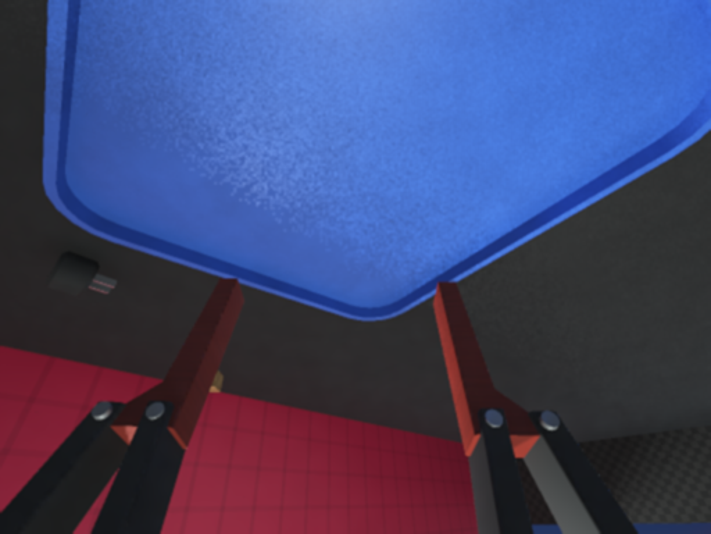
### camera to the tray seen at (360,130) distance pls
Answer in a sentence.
The range from the camera to the tray seen at (360,130) is 18.6 cm.

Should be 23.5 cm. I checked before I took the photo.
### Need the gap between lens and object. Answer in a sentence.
The depth of the tray seen at (360,130) is 23.5 cm.

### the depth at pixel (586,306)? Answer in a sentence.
The z-distance from the camera to pixel (586,306) is 46.1 cm.

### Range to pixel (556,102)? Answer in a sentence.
The distance from the camera to pixel (556,102) is 22.3 cm.

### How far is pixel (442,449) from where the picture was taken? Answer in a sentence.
The range from the camera to pixel (442,449) is 130.7 cm.

